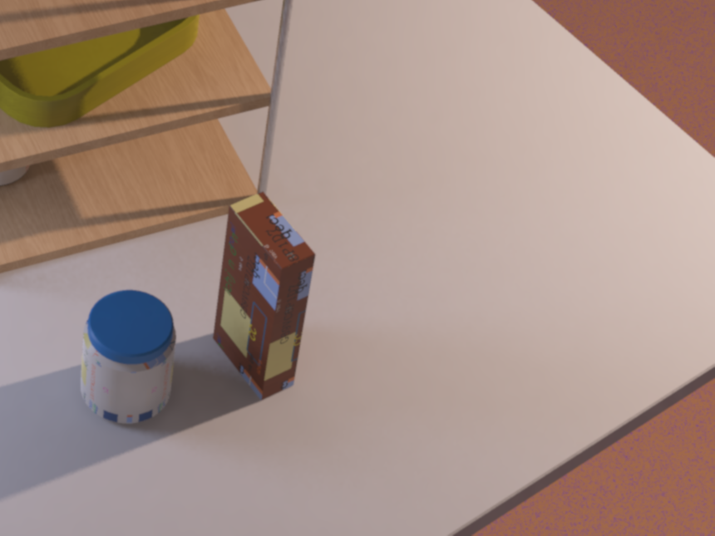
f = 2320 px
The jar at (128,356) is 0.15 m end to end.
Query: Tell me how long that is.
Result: 0.15 m
